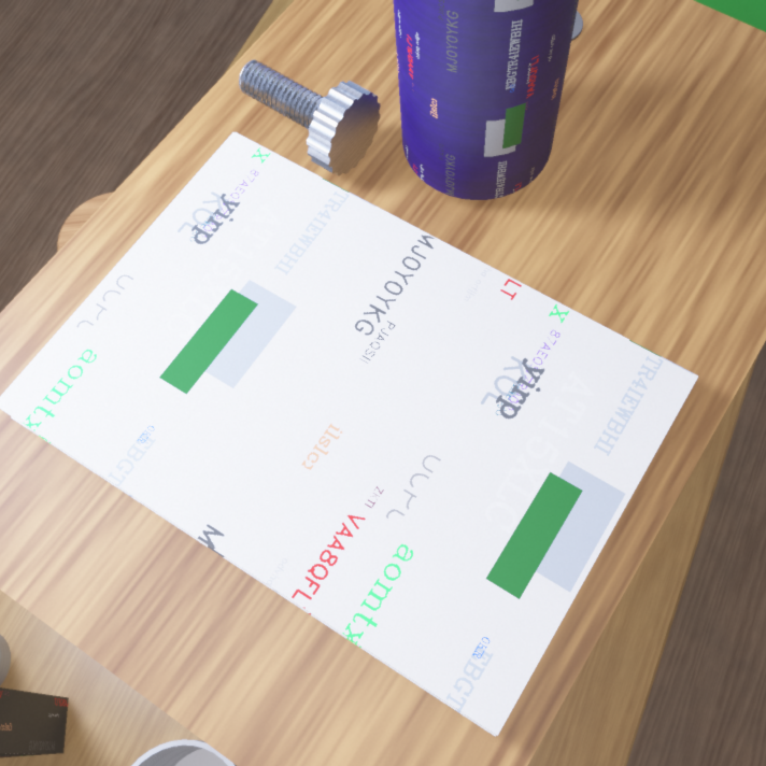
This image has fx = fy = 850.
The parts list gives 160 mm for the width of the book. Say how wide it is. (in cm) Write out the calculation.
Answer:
True size ≈ 16.0 cm (from the question)
There's nothing to calculate: the width is 16.0 cm.
